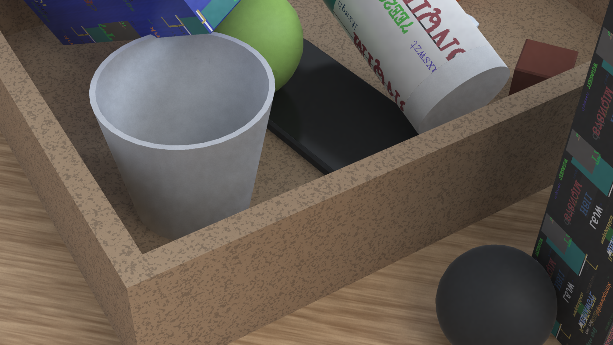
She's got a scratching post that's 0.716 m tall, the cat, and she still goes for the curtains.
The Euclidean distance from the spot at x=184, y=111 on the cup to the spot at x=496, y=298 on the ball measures 0.206 m.
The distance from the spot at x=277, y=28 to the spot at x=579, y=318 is 0.224 m.
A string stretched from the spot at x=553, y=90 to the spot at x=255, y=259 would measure 0.181 m.
